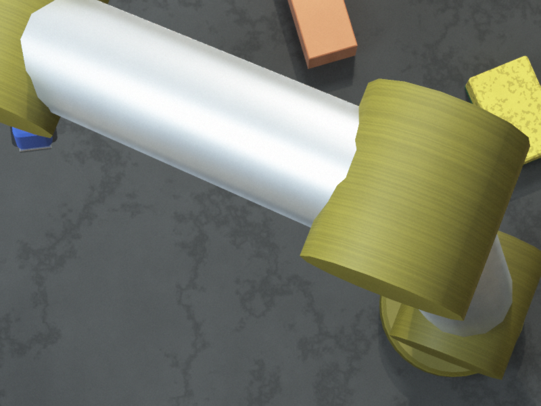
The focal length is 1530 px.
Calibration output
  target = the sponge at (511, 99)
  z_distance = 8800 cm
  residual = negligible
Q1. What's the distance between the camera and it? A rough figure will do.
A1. 8800 cm can't be right. It looks like about 135 cm.

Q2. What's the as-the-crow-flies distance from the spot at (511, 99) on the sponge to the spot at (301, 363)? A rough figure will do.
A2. Roughly 30 cm.

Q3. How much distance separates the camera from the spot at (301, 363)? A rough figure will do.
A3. Roughly 136 cm.

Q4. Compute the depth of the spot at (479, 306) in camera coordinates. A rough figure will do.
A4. Roughly 105 cm.

